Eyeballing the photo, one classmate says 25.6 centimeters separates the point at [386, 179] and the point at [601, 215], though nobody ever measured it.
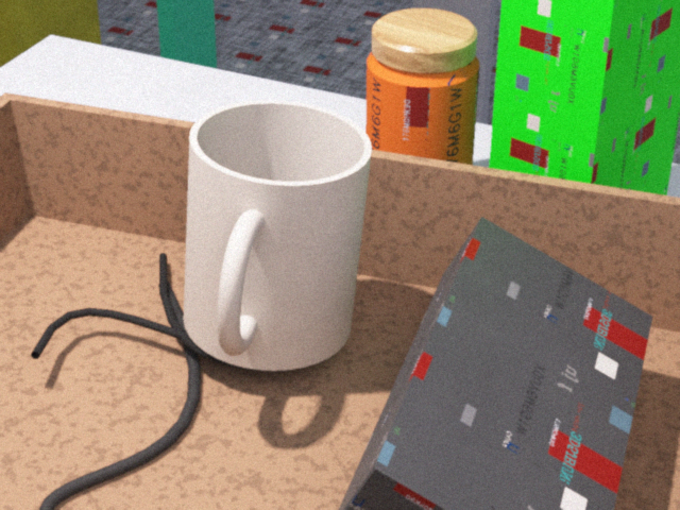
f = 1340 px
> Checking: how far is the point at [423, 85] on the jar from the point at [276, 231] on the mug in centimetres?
Around 15.9 centimeters, point to point.
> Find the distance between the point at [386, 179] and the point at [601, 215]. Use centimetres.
10.8 centimeters or so.
